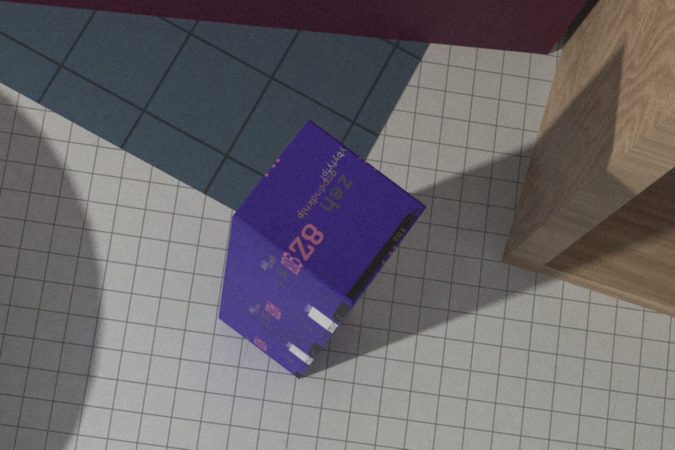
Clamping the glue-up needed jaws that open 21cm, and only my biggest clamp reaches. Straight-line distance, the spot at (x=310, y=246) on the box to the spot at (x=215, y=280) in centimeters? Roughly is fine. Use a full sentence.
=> From the spot at (x=310, y=246) on the box to the spot at (x=215, y=280) it is 20cm.
